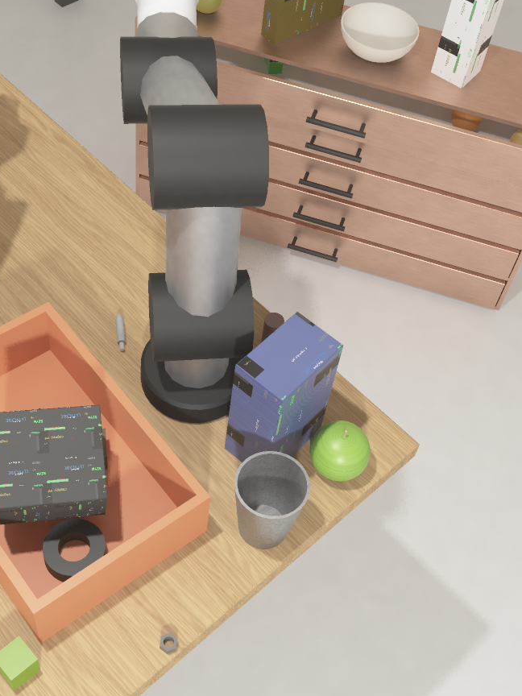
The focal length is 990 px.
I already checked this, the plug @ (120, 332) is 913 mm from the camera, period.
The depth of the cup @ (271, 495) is 817 mm.
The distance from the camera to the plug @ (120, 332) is 913 mm.
